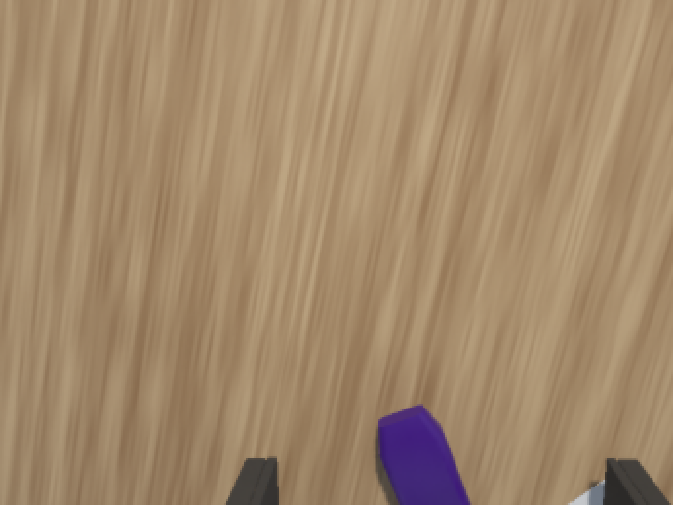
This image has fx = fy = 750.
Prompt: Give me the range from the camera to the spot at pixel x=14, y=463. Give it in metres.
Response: 0.166

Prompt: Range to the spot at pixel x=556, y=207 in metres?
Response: 0.151

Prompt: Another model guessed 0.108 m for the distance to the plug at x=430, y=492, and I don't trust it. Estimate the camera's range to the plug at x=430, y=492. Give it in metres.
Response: 0.154

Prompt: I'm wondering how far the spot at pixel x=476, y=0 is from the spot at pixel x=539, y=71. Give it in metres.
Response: 0.018

